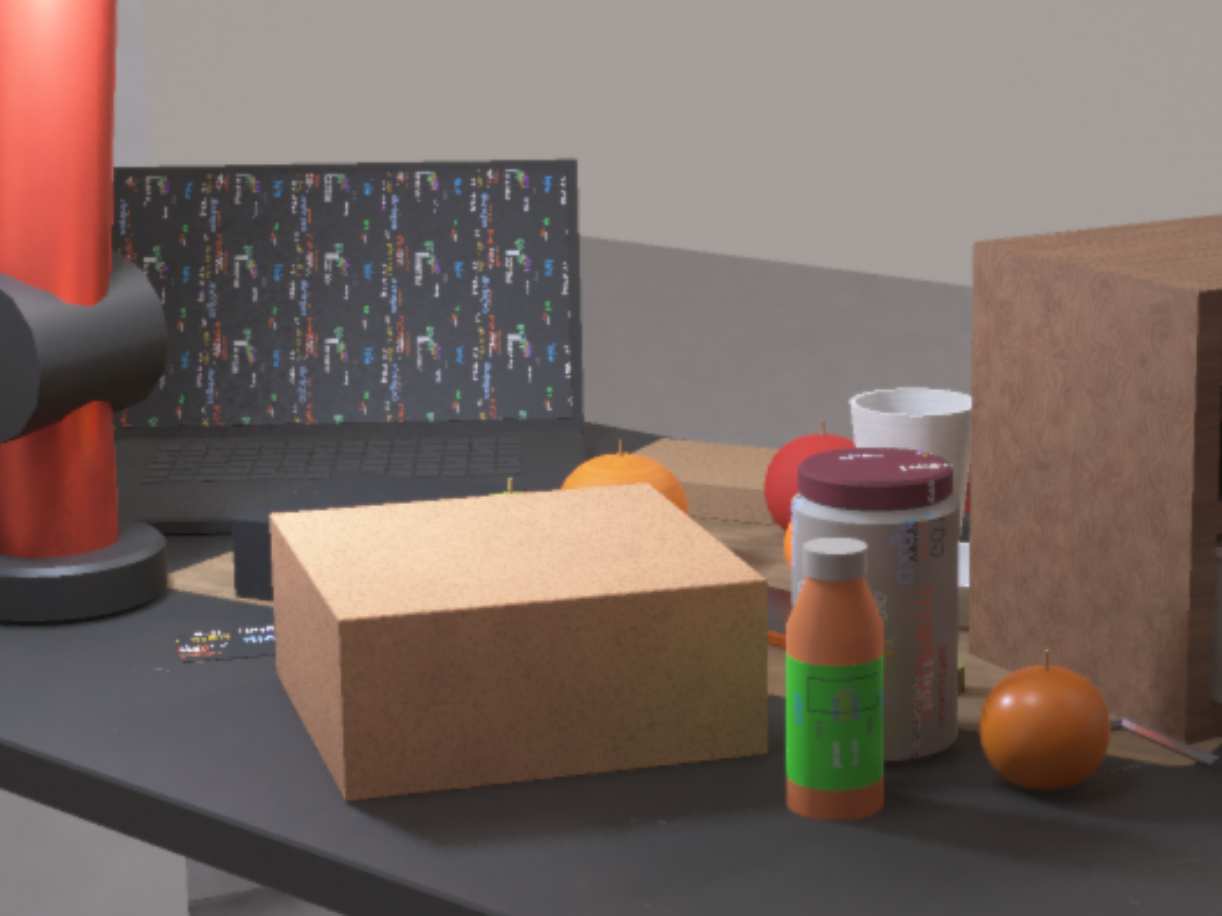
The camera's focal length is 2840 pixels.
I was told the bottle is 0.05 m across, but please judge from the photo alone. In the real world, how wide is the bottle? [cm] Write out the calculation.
Distance ≈ 134.4 cm
Edges: (787, 679), (882, 679)
Apparent span = 882 - 787 = 95 px
Actual span = distance * apparent span / focal length = 134.4 * 95 / 2840 = 4.5 cm
